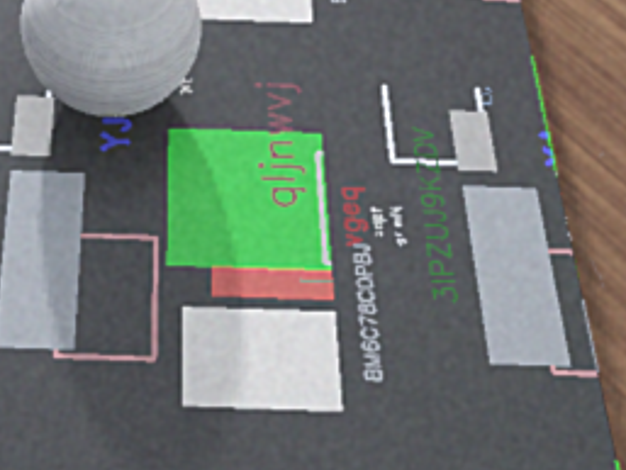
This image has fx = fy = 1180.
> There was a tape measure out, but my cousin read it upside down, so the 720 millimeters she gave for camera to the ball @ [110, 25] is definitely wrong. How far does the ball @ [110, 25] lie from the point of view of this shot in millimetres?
Depth: 236 millimeters.
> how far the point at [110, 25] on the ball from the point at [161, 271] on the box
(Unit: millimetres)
Straight line: 53 millimeters.
